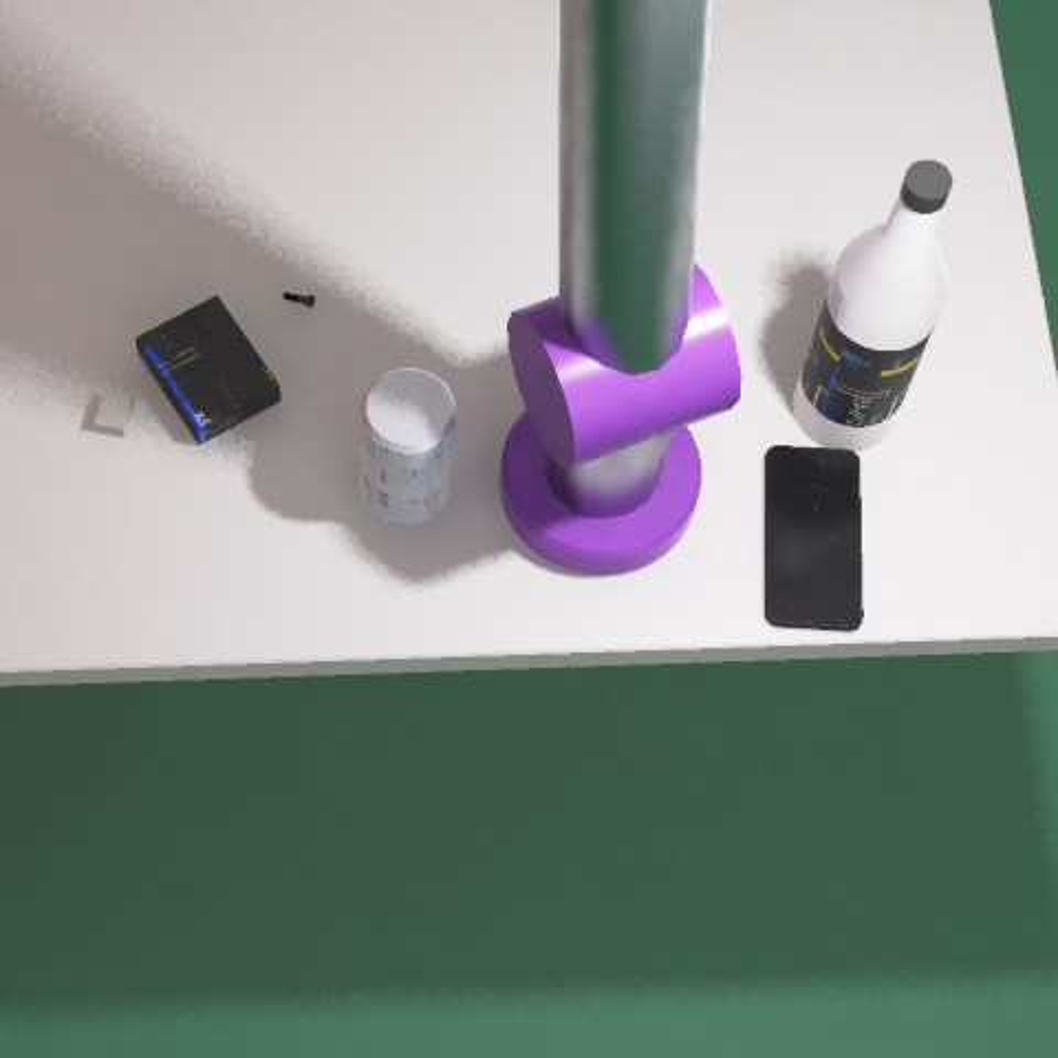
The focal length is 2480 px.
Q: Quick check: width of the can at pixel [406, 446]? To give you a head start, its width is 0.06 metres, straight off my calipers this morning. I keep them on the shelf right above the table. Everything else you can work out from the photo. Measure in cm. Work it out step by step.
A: Physical span ≈ 6.0 cm (as stated)
So the width is 6.0 cm.
